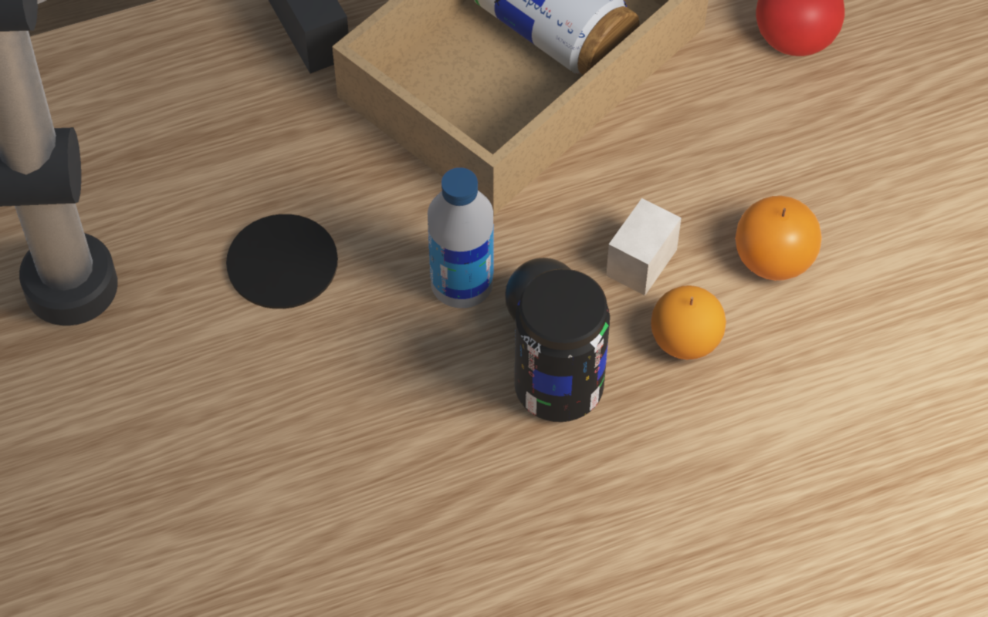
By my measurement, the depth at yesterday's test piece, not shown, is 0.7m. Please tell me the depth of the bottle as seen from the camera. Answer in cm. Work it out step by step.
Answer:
Real size ≈ 5.4 cm
Opposite edges: (428, 237), (492, 237)
Size in pixels = 492 - 428 = 64 px
Focal length ≈ 2070 px
Distance from the camera = focal length * real size / size in pixels = 2070 * 5.4 / 64 = 174.7 cm
